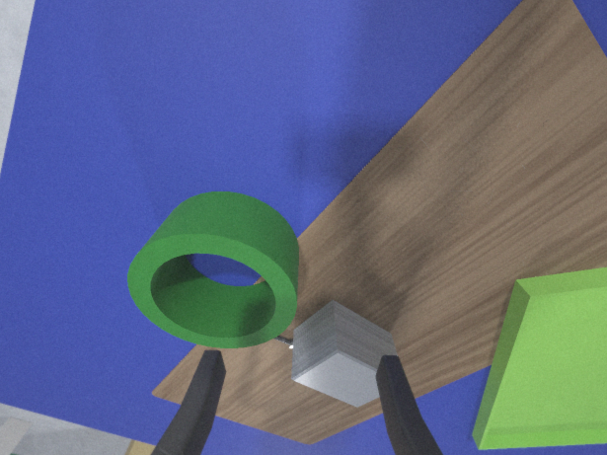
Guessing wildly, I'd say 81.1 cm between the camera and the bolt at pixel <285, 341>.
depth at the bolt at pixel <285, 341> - 25.9 cm
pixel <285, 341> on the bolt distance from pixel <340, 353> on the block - 8.1 cm
